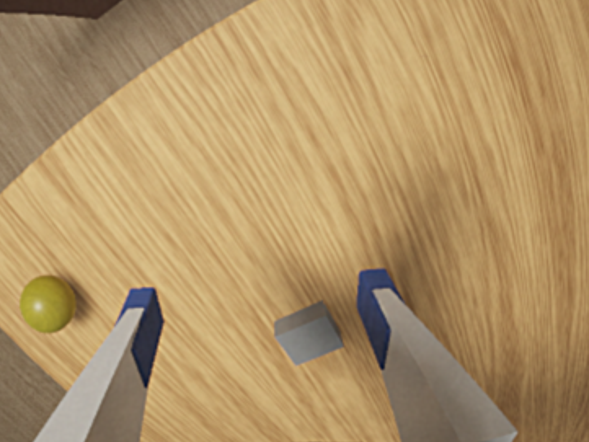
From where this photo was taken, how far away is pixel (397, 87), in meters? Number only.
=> 0.218
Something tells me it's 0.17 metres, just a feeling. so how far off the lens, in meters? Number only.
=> 0.218
